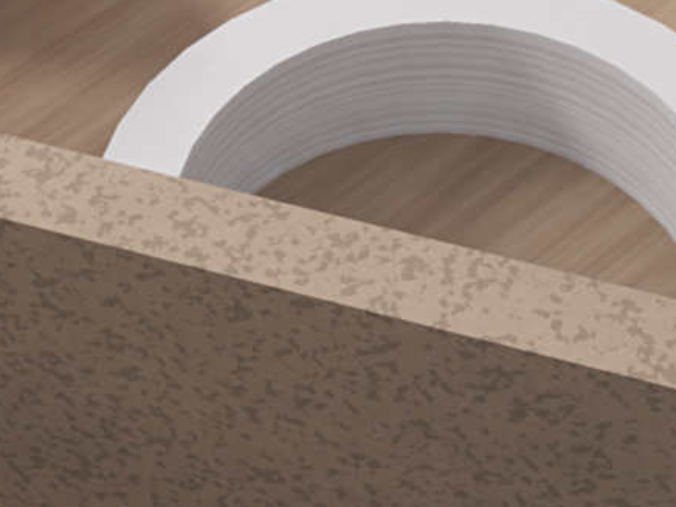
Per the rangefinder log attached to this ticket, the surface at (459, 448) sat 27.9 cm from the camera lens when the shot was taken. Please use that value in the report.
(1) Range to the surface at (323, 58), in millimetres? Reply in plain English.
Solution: 471 mm from the camera.
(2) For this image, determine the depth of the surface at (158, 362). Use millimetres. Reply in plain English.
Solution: The camera is 285 mm from the surface at (158, 362).
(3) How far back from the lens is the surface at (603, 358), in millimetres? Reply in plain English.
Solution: It's 261 mm away.
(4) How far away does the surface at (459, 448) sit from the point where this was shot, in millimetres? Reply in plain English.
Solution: Depth: 279 mm.
